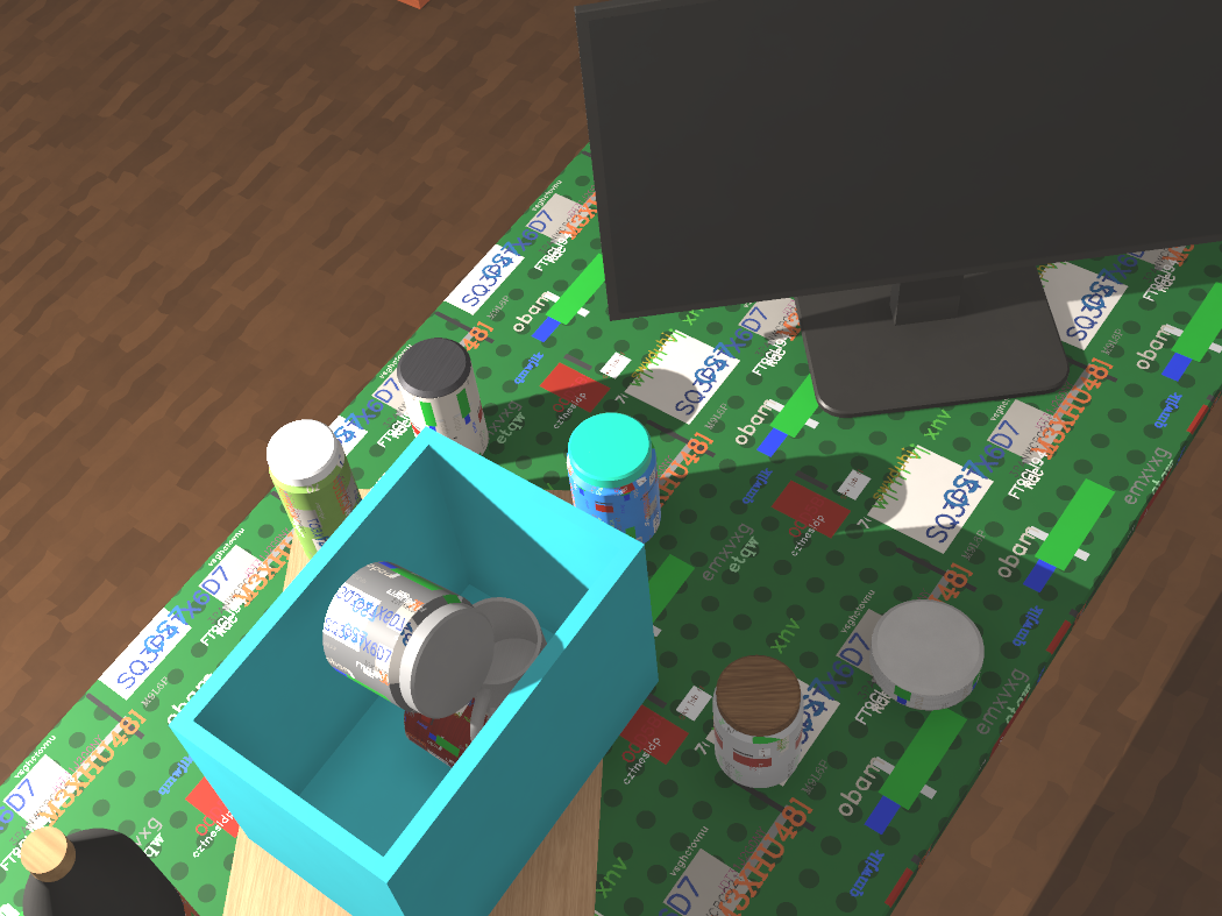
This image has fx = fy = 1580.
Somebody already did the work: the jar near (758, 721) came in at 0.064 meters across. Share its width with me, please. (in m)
0.064 meters

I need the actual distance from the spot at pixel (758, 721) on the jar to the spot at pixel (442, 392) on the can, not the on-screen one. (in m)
about 0.395 meters

